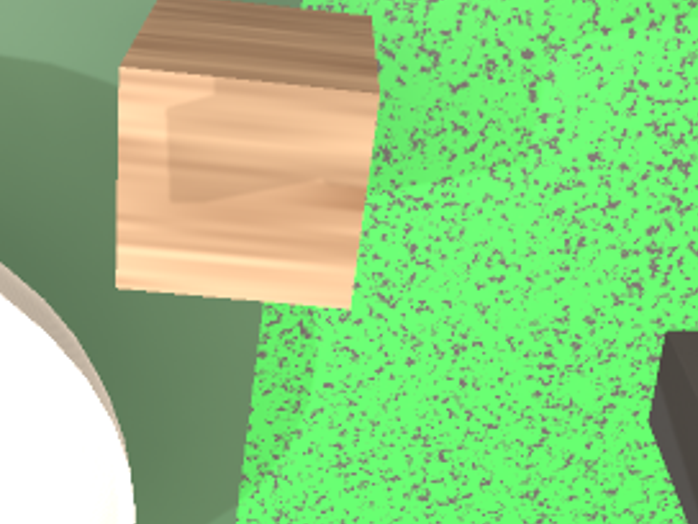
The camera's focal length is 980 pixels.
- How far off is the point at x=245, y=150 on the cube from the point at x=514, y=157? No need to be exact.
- 7 cm.
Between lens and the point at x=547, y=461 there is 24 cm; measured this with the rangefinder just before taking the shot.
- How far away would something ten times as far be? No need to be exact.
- 240 cm.
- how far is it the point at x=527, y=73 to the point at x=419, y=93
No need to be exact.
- 2 cm.
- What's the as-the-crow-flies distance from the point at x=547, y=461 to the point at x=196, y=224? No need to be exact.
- 12 cm.
